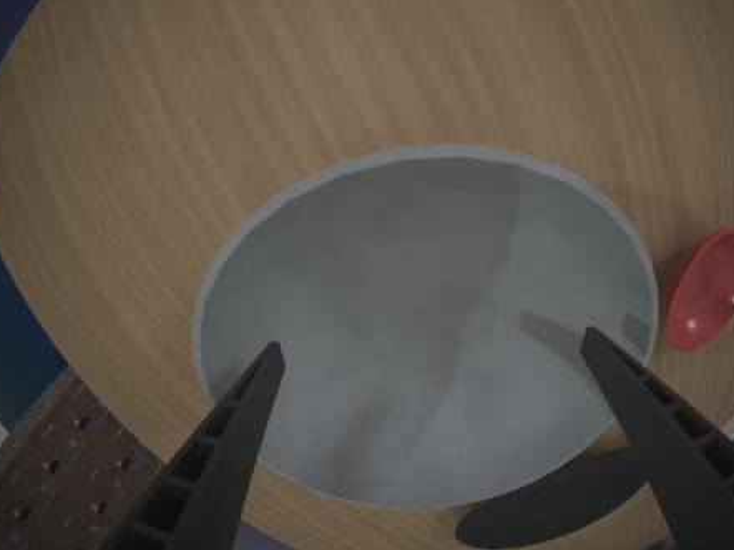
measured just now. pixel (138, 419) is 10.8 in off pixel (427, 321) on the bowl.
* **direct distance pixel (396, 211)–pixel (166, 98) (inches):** 4.9
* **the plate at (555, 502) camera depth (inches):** 11.1
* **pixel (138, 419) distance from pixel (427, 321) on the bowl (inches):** 10.8
